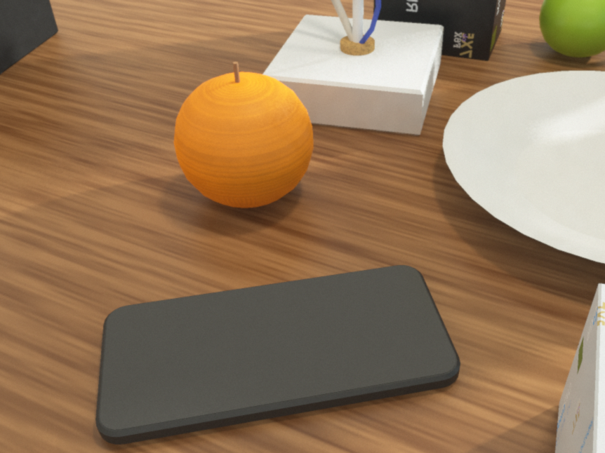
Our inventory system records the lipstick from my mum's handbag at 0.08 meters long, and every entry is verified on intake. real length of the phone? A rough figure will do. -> 0.14 meters
